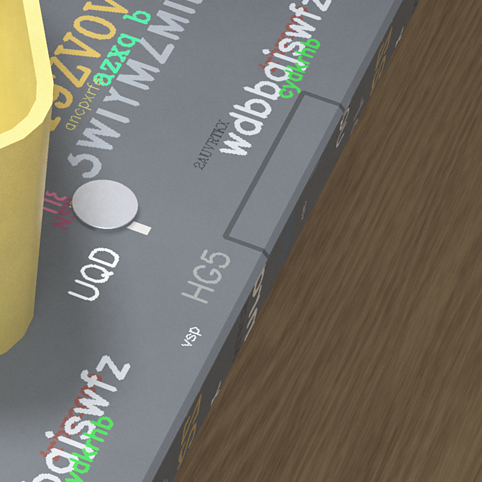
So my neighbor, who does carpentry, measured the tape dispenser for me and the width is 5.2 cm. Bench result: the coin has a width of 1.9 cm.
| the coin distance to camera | 74.9 cm |
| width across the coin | 1.9 cm |
